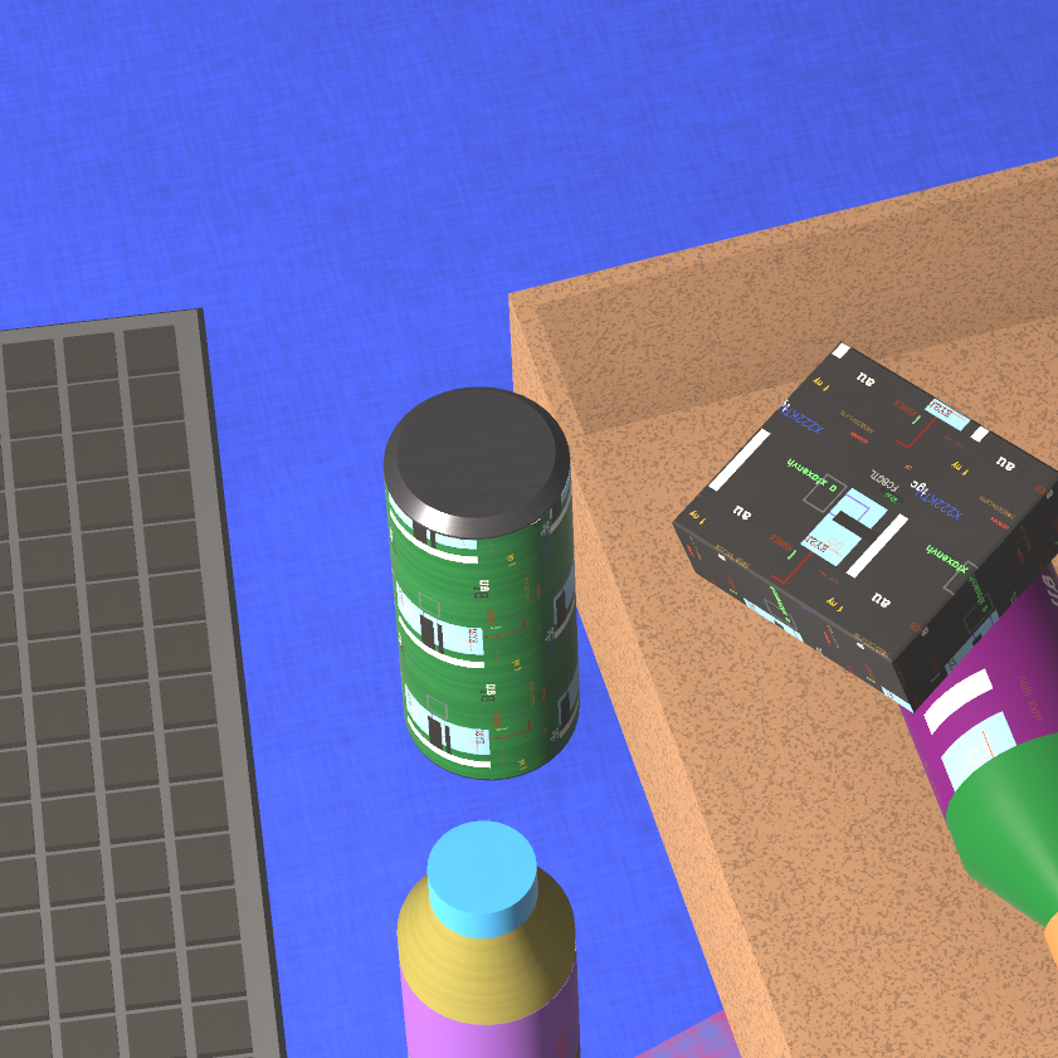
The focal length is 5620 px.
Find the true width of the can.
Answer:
5cm
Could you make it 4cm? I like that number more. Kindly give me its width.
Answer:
5cm
